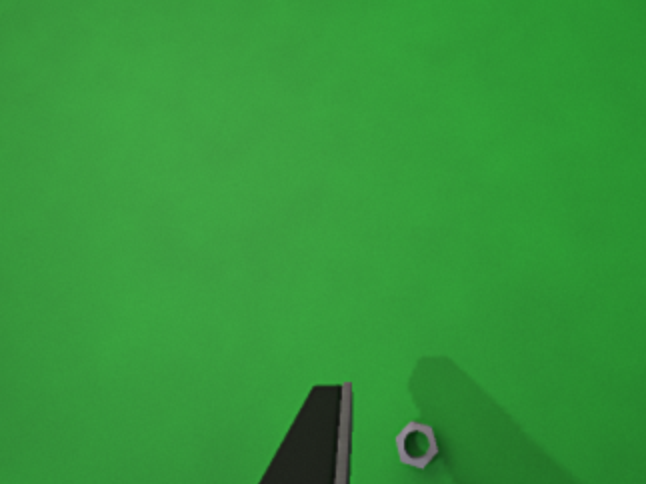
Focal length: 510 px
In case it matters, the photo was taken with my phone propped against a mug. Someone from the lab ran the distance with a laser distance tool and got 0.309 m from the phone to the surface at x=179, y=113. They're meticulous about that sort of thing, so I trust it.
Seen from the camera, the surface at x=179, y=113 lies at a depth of 0.309 m.
